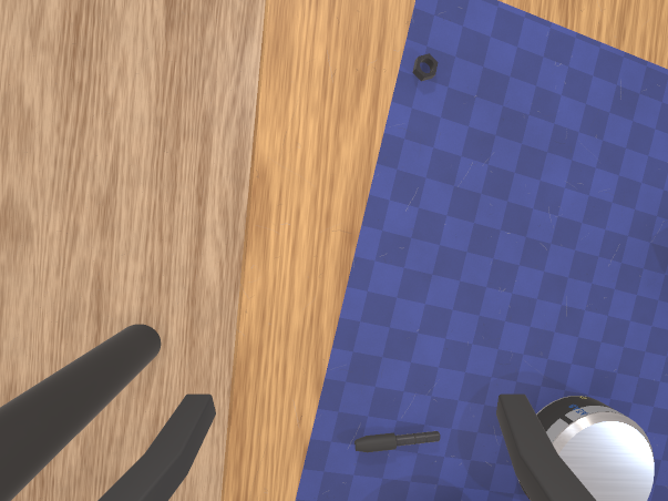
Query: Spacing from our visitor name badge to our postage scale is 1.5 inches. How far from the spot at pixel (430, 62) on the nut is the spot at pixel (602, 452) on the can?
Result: 10.4 inches
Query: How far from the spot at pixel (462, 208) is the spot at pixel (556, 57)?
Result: 4.7 inches
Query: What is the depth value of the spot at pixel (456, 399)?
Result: 10.6 inches
